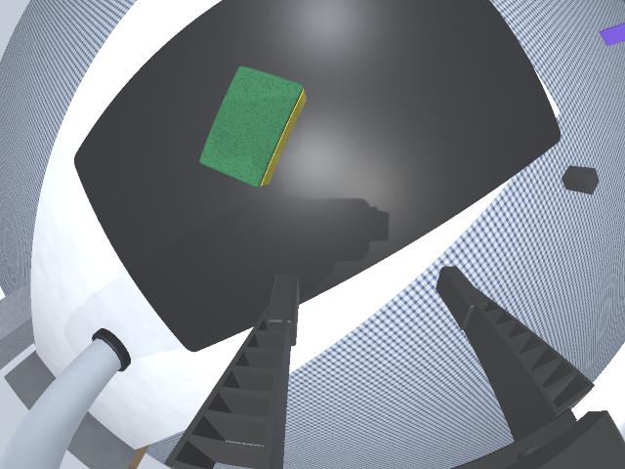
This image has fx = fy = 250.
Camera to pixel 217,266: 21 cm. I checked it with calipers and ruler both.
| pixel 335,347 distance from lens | 95 cm |
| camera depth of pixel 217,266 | 21 cm |
